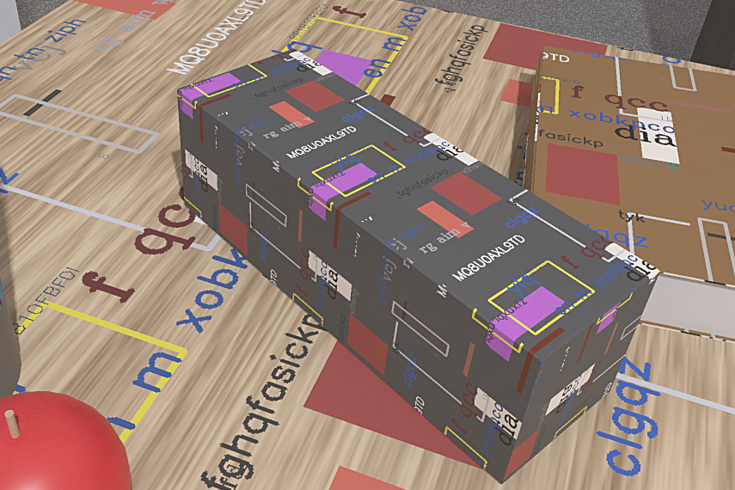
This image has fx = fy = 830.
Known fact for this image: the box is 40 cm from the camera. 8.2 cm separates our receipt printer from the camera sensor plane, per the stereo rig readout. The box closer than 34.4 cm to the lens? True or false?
false
